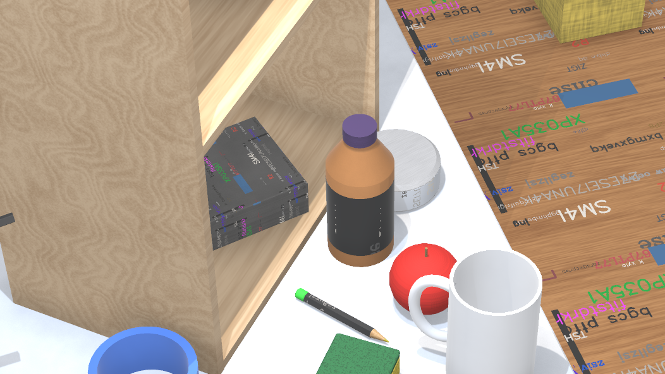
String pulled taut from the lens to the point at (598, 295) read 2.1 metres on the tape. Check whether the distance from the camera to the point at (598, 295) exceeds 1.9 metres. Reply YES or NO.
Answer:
YES
